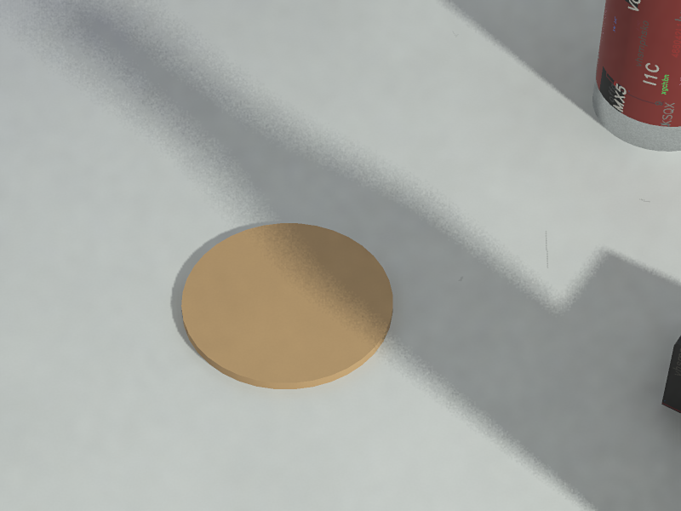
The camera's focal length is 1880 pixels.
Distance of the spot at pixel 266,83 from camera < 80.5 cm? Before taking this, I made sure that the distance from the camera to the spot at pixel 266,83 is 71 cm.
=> yes
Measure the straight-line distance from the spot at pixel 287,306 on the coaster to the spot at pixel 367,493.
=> 7.8 cm
